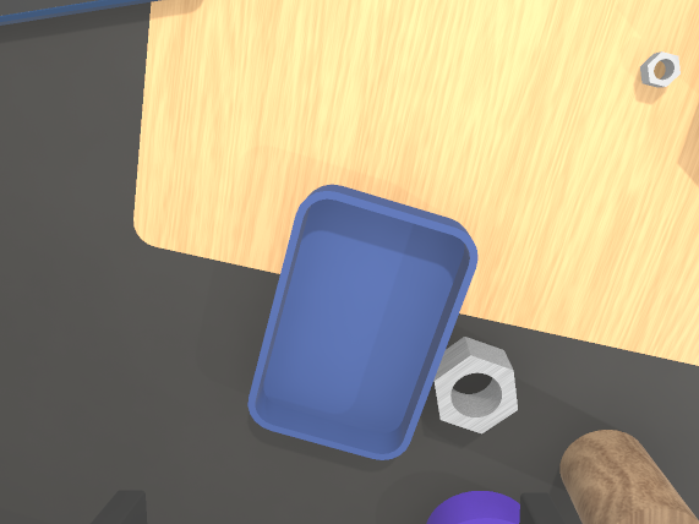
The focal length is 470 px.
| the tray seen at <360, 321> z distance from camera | 9.6 inches |
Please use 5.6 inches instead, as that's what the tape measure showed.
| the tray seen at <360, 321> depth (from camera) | 5.6 inches |
